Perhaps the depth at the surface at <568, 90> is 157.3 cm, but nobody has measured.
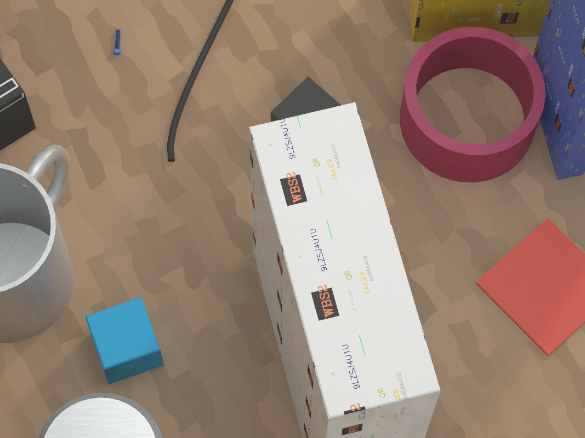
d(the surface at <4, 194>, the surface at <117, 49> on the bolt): 14.9 cm
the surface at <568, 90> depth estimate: 111.1 cm
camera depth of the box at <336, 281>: 94.2 cm
